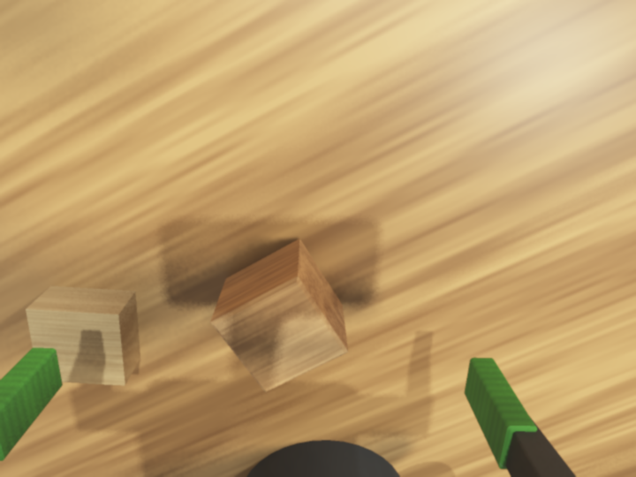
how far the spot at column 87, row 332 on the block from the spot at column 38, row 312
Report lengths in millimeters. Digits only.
17

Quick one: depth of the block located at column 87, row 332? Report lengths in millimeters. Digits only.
155

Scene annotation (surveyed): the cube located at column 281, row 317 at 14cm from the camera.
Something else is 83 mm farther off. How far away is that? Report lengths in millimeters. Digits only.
223

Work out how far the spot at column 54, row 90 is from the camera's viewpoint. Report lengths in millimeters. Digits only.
144

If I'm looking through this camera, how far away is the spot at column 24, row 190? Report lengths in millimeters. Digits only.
156

